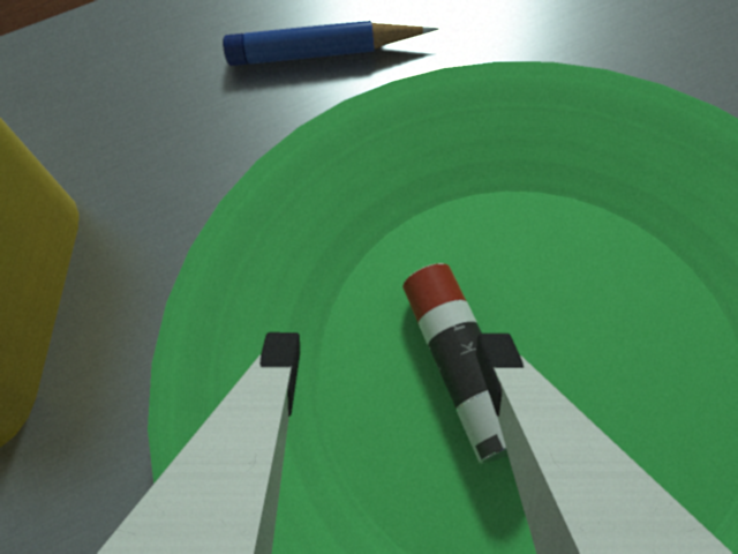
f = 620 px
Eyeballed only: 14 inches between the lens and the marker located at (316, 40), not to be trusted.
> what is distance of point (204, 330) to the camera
8.4 inches.
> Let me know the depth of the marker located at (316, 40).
10.9 inches.
